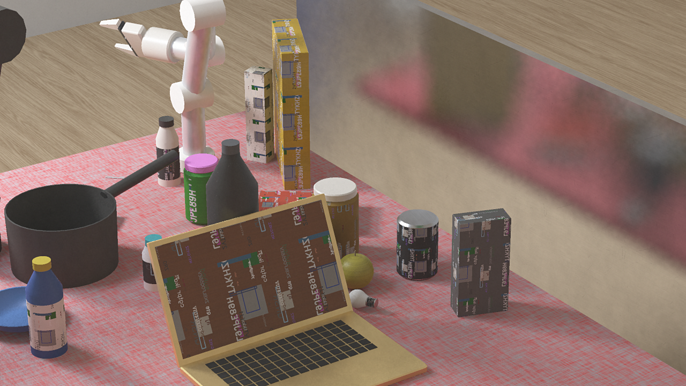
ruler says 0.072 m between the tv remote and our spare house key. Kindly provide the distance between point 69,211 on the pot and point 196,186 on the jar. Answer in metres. 0.24 m
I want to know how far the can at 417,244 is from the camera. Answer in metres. 3.08 m
